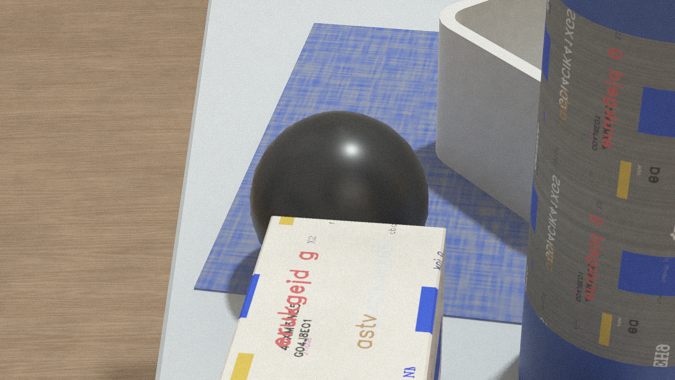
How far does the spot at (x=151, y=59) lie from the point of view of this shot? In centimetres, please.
204.5 cm

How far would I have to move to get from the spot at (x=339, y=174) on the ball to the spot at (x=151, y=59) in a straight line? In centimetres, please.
162.2 cm

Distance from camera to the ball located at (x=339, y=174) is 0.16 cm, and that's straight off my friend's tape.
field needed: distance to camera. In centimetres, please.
0.16 cm can't be right. It looks like about 46.2 cm.

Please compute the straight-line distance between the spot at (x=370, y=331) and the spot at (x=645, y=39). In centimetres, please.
11.4 cm

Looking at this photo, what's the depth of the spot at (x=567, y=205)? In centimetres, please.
39.2 cm

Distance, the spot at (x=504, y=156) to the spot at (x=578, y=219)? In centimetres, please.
14.9 cm

